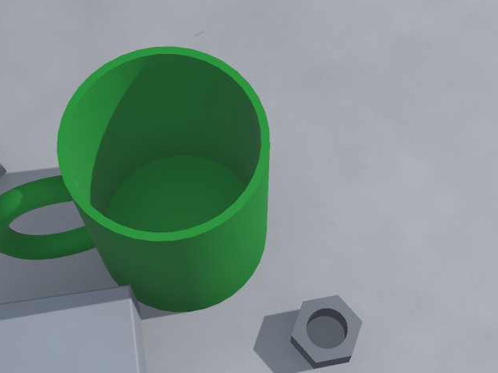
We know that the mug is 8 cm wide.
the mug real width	8 cm.
